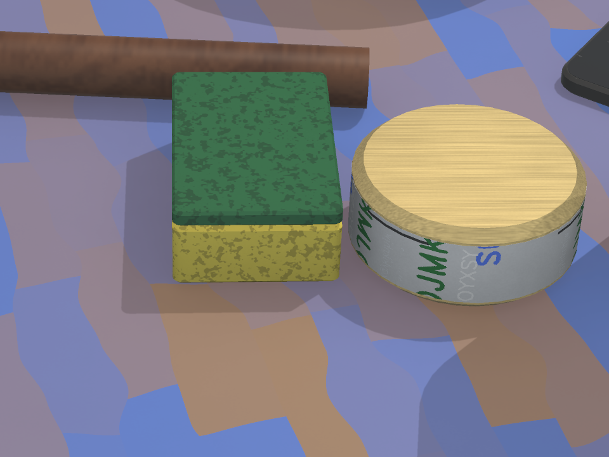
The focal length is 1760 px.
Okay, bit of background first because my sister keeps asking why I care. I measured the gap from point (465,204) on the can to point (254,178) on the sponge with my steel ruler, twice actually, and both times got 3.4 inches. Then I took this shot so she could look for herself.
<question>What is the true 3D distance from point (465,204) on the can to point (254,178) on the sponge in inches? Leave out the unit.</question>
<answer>3.4</answer>
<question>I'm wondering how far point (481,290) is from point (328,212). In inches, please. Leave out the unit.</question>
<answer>2.7</answer>
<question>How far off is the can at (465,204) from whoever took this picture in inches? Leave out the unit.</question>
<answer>27.6</answer>
